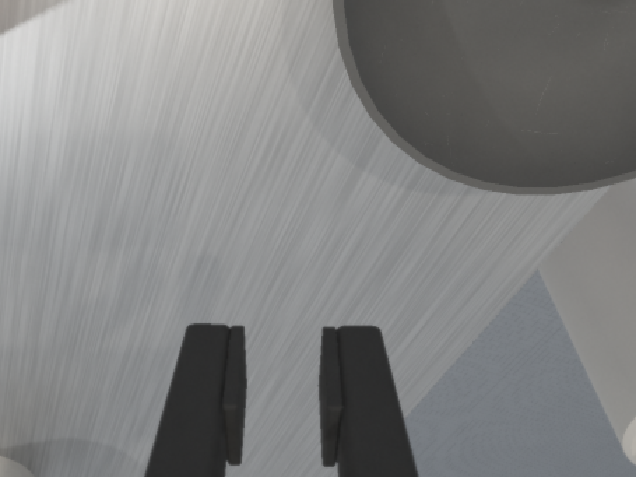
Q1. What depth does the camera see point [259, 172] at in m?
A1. 0.227

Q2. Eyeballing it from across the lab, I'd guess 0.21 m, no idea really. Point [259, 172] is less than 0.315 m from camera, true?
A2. Yes

